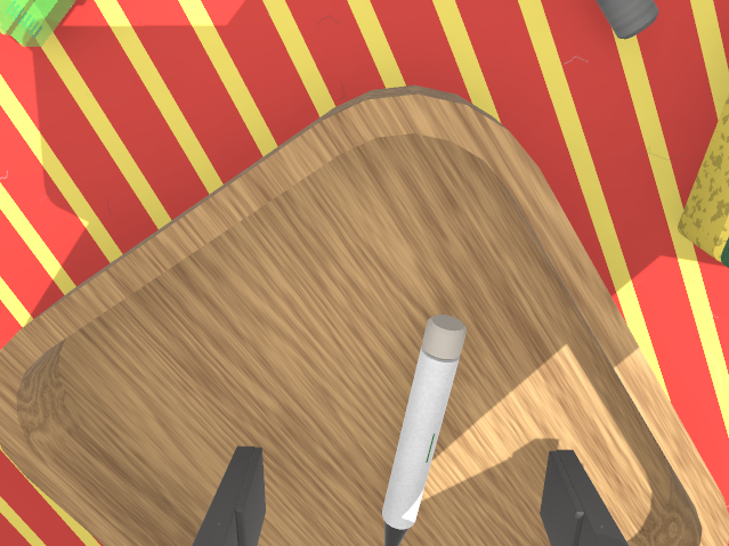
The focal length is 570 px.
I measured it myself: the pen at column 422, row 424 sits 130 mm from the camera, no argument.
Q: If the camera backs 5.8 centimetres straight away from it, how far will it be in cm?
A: Going by the figure you gave, it's 18.8 centimetres.
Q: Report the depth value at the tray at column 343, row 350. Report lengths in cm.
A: It's 13.4 centimetres away.
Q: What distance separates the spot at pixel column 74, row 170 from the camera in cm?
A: Depth: 12.4 centimetres.
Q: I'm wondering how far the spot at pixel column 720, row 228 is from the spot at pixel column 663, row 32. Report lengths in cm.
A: I get 3.9 centimetres.
